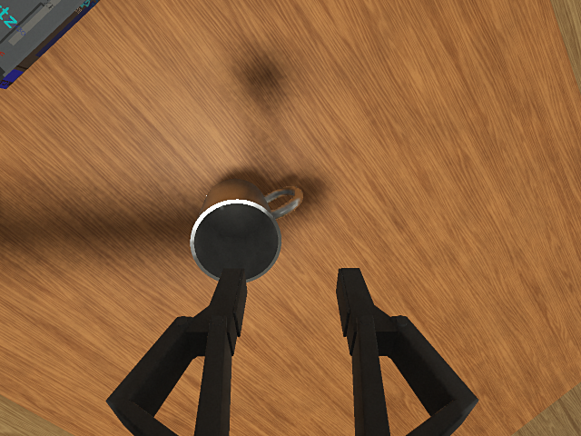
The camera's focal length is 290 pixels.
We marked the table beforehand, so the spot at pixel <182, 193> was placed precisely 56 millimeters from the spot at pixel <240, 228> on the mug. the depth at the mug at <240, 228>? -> 255 millimeters
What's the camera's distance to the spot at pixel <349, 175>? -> 264 millimeters
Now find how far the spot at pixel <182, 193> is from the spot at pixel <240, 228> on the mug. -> 56 millimeters
